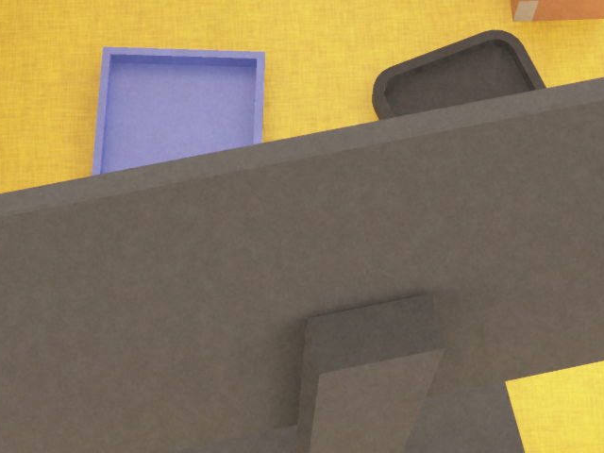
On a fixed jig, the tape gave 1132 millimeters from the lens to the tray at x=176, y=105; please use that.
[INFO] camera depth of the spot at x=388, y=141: 538 millimeters
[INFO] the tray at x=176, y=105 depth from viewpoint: 1132 millimeters
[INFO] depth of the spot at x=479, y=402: 1039 millimeters
